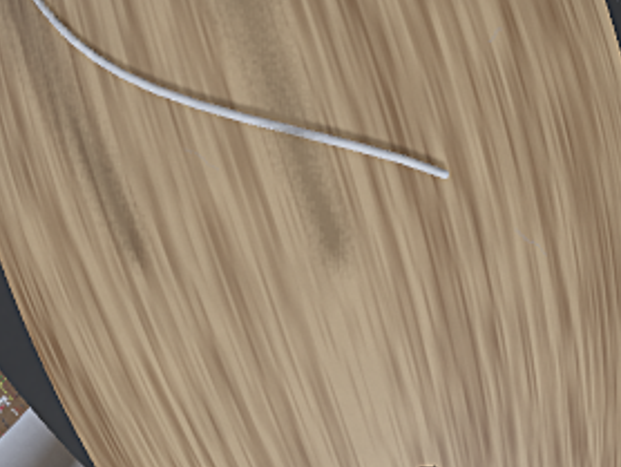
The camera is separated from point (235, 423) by 7.7 inches.
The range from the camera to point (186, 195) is 7 inches.
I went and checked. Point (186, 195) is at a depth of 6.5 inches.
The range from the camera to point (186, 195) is 6.5 inches.
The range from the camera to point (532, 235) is 6.6 inches.
